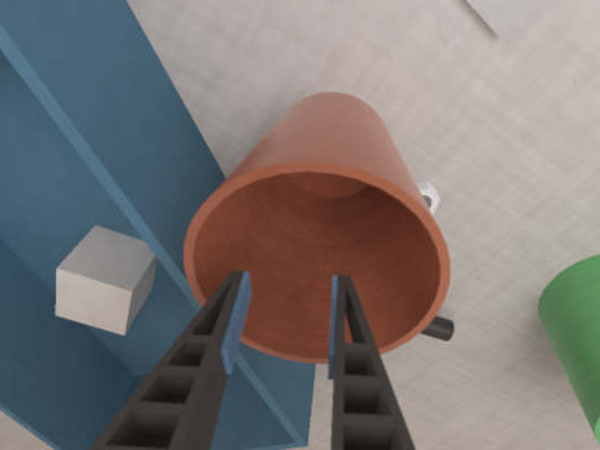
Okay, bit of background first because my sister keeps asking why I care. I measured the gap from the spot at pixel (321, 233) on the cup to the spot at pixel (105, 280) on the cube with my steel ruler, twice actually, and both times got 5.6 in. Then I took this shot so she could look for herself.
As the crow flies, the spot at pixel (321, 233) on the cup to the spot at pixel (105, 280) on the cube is 5.6 in.
